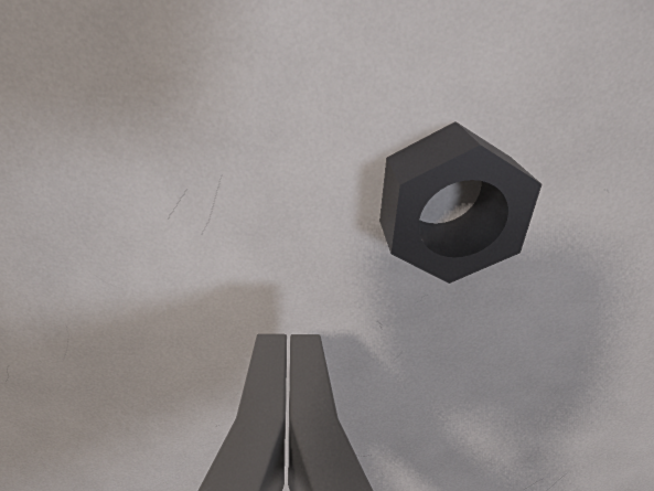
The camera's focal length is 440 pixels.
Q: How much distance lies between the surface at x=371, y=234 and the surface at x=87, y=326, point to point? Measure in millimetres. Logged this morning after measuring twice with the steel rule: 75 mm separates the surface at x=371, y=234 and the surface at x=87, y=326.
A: 75 mm.
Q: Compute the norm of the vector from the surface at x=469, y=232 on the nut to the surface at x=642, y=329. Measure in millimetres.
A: Around 66 mm.
